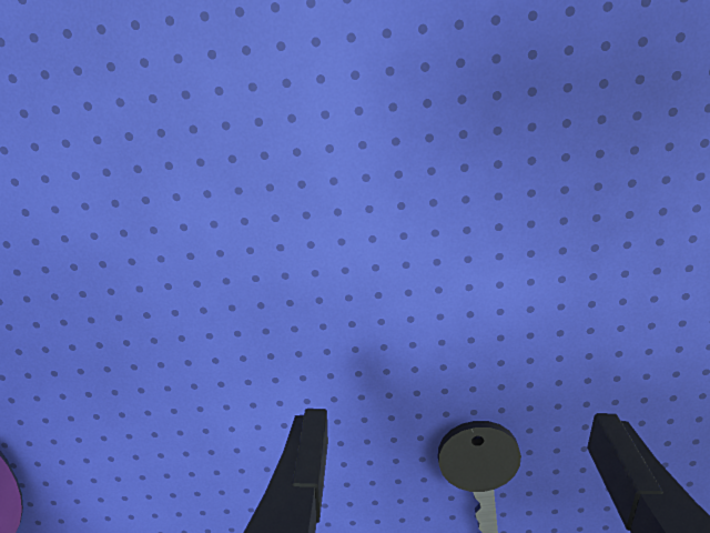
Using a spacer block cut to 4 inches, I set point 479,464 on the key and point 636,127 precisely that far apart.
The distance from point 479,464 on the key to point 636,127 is 4 inches.
